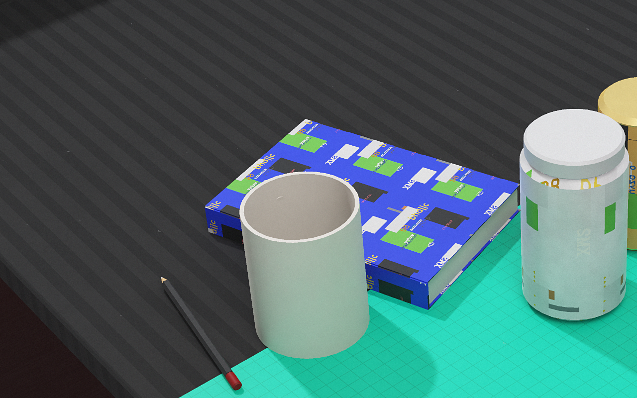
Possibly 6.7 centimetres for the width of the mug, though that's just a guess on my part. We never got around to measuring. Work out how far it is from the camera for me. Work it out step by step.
Physical size ≈ 8.4 cm
Edges: (248, 273), (364, 257)
Size in pixels = √((364 - 248)² + (273 - 257)²) = 117 px
Focal length ≈ 1700 px
Depth = focal length · physical size / size in pixels = 1700 · 8.4 / 117 = 122.1 cm
